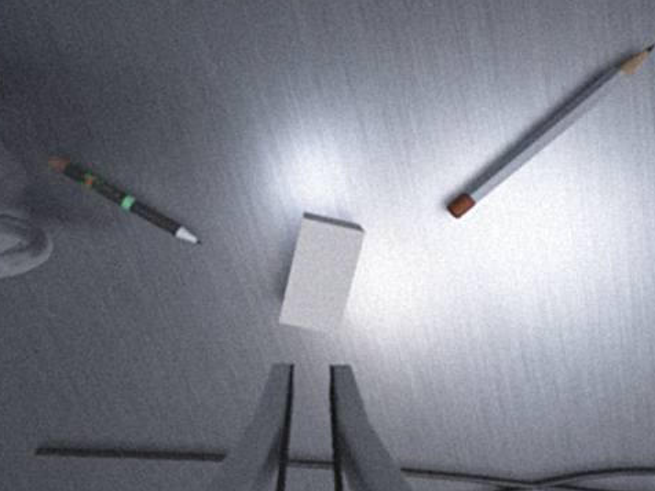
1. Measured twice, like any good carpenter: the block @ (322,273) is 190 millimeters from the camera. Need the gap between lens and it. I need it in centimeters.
19
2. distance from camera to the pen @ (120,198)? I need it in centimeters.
19.4
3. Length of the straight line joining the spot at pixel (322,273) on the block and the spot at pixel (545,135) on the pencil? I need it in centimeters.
13.4
